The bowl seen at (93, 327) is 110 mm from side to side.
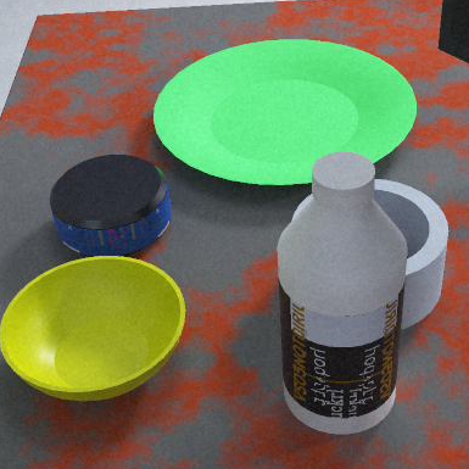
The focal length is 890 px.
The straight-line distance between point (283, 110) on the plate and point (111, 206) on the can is 202 mm.
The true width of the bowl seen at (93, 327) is 110 mm.
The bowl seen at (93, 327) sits 578 mm from the camera.
